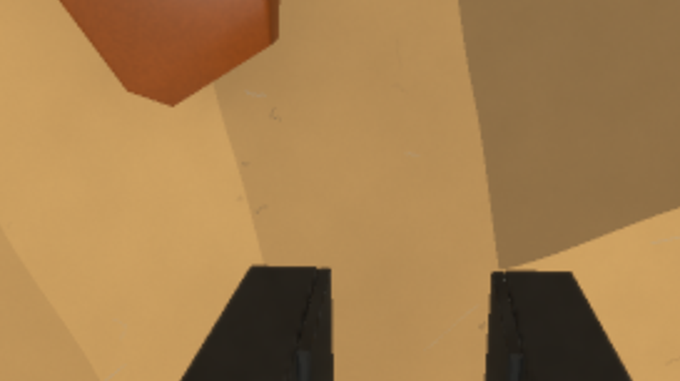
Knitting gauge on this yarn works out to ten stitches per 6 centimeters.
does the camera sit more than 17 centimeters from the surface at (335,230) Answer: No.
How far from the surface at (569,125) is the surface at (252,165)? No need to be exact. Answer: Going straight from the surface at (252,165) to the surface at (569,125) covers 6 centimeters.
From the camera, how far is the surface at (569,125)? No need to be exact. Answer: The z-distance from the camera to the surface at (569,125) is 13 centimeters.
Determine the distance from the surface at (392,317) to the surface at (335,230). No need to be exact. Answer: Measured point to point, the surface at (392,317) and the surface at (335,230) are 2 centimeters apart.
